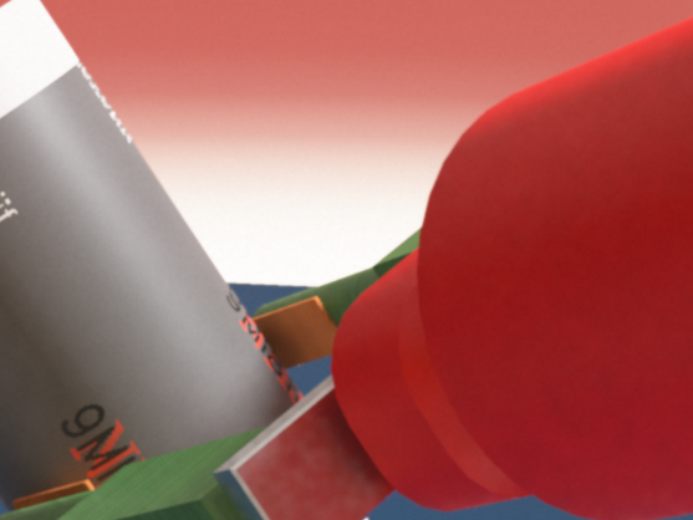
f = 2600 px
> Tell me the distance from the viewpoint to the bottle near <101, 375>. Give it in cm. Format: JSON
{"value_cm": 43.7}
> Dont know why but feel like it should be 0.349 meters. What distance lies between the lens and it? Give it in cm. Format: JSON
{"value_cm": 43.7}
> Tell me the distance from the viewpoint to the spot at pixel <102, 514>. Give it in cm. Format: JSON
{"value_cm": 38.5}
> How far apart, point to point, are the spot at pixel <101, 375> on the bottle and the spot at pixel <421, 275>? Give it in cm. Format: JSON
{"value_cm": 11.5}
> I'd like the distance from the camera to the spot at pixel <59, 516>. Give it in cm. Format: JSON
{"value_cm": 42}
